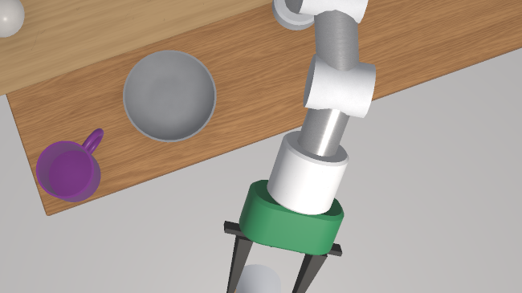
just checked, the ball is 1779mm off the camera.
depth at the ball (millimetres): 1779
